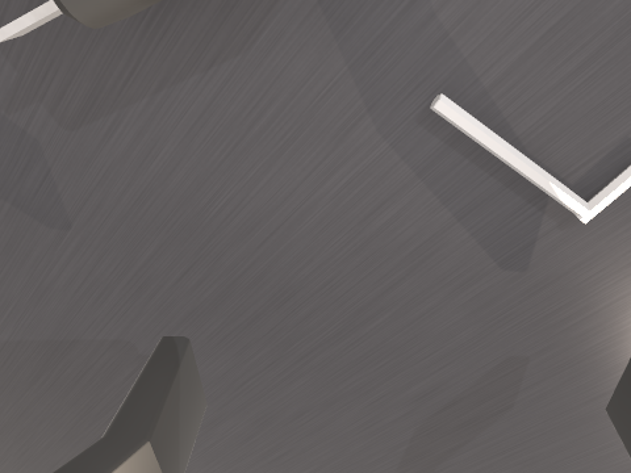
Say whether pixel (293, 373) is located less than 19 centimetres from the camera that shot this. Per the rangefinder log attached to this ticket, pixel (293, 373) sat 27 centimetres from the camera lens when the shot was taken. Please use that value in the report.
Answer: nope
